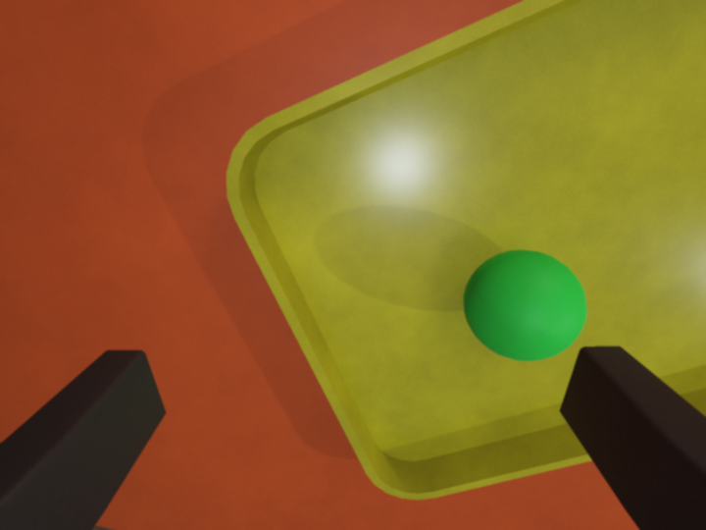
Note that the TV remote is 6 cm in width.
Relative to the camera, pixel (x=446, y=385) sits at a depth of 23 cm.
